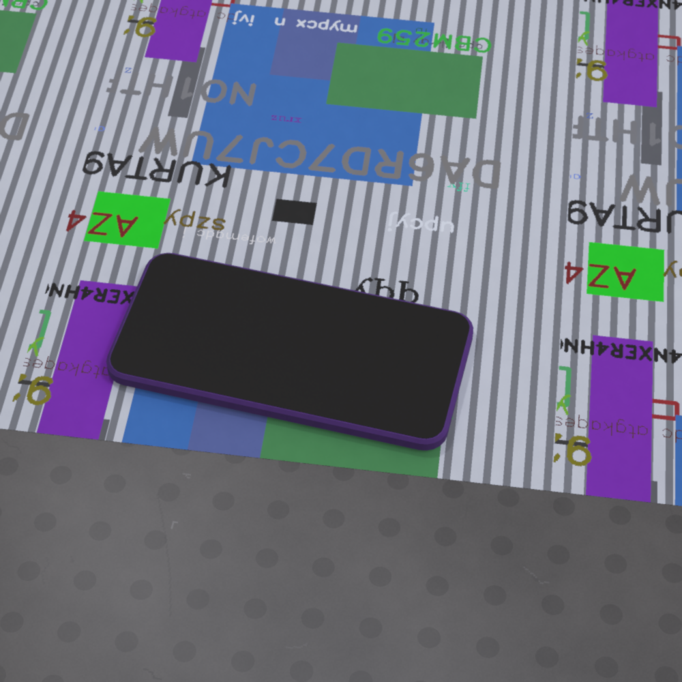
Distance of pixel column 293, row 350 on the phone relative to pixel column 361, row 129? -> approx. 15 cm
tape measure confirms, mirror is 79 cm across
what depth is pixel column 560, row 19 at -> approx. 91 cm
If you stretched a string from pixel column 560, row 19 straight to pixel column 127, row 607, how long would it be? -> approx. 42 cm
